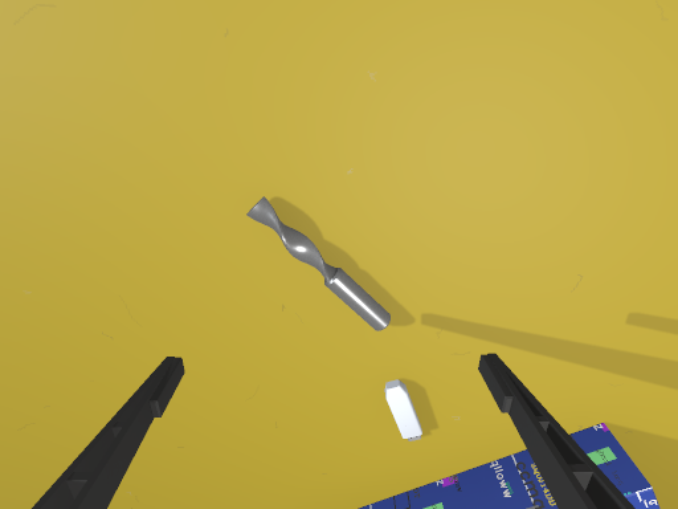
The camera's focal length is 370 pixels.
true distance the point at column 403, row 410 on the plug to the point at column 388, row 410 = 1.4 cm.
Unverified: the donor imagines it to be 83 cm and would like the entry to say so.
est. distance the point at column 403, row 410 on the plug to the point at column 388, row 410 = 1.4 cm.
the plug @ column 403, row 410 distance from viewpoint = 20.8 cm.
